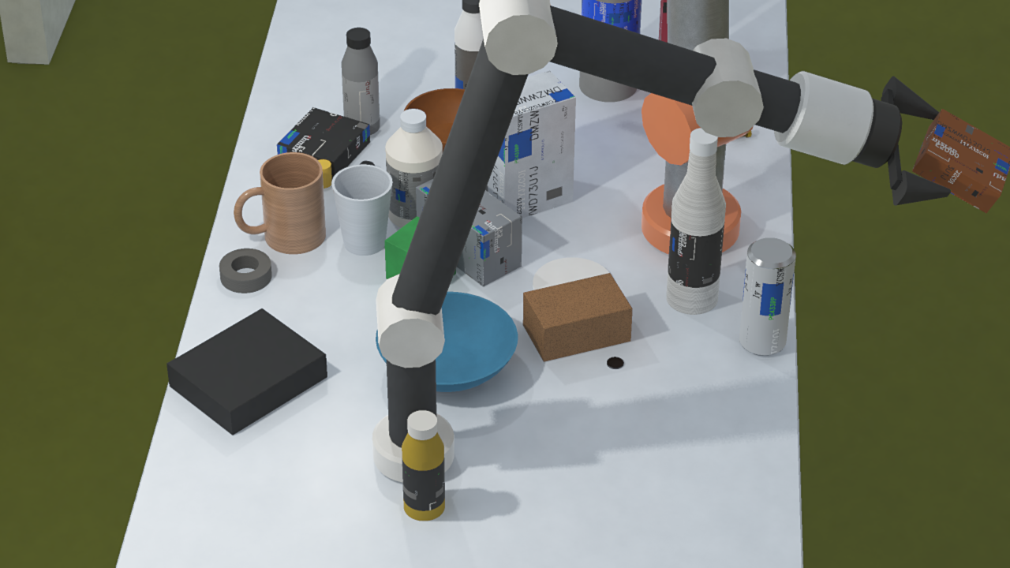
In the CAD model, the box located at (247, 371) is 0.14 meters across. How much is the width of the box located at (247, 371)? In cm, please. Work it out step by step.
True span = 14.0 cm (as stated)
Answer: 14.0 cm
